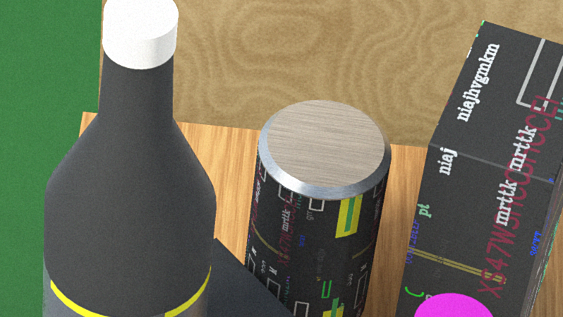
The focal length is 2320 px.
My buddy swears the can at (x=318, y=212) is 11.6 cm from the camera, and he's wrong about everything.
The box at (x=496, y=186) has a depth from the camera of 108.3 cm.
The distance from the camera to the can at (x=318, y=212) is 112.8 cm.
